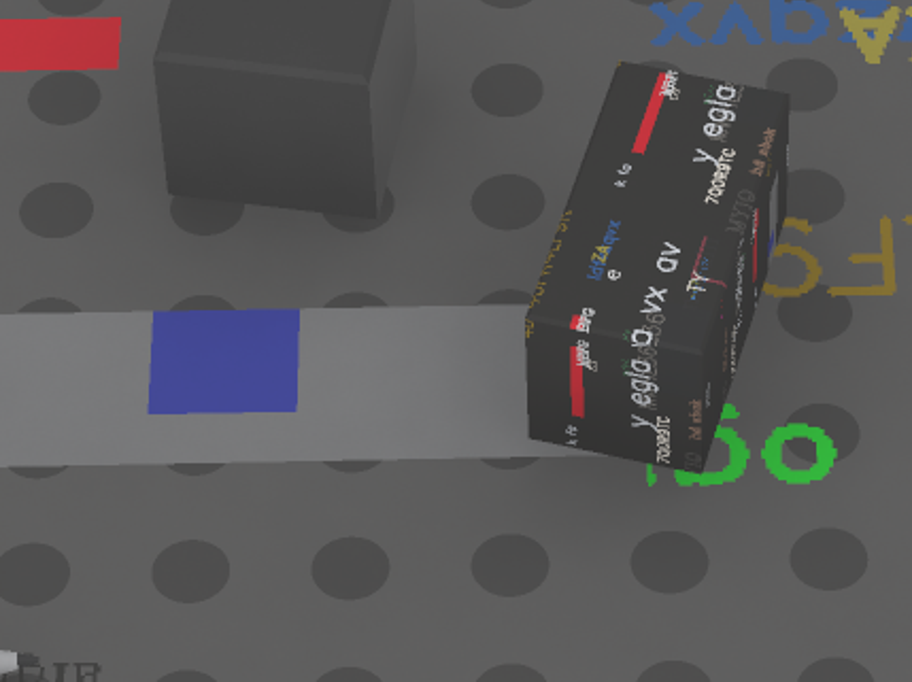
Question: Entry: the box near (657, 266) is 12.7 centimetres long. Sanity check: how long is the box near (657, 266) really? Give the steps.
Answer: Real size = 12.7 cm (your figure)
No estimate is needed, so the answer is 12.7 cm.
